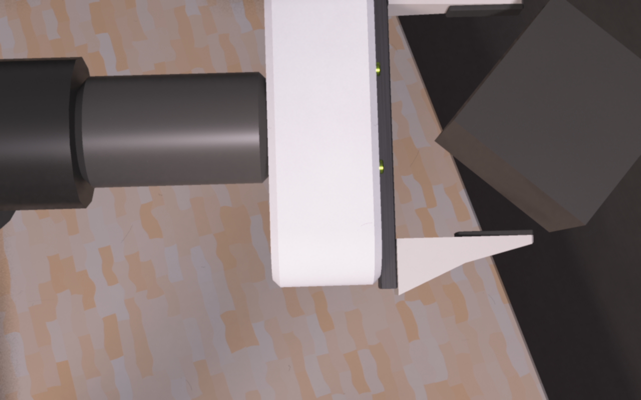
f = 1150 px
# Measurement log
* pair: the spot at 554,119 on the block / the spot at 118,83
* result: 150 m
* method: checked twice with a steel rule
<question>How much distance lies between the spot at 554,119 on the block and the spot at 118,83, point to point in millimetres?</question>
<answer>150 m can't be right. It looks like about 150 millimeters.</answer>
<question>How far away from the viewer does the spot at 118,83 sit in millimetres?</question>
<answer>399 millimeters.</answer>
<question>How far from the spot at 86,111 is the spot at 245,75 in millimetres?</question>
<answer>56 millimeters.</answer>
